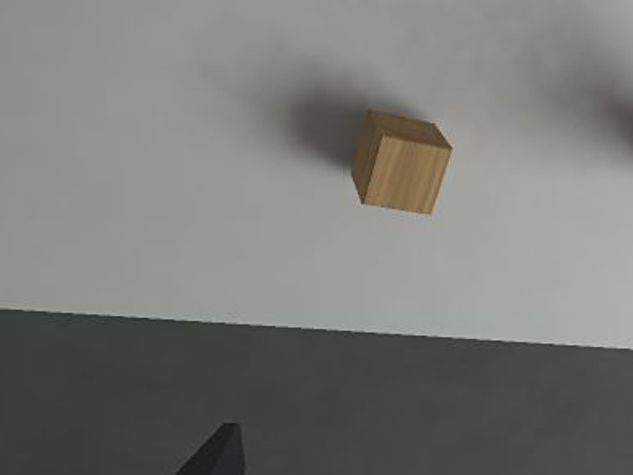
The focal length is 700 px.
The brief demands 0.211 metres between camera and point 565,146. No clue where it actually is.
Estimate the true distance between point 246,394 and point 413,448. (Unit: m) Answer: 0.093 metres
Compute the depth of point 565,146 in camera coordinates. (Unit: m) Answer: 0.279 metres
